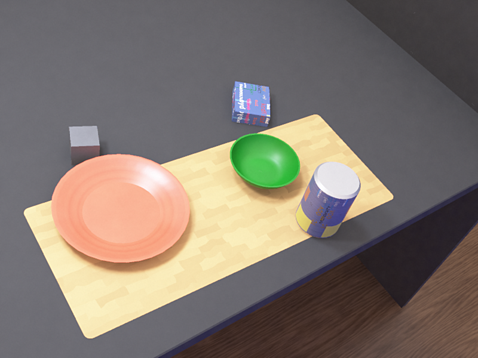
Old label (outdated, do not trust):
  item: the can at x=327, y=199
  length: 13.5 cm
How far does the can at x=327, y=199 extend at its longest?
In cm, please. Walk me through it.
Distance from the camera ≈ 89.5 cm
Opposite edges: (310, 234), (344, 165)
Span in the image = √((344 − 310)² + (234 − 165)²) = 77 px
Focal length ≈ 570 px
Actual span = distance from the camera × span in the image ÷ focal length = 89.5 × 77 ÷ 570 = 12.1 cm
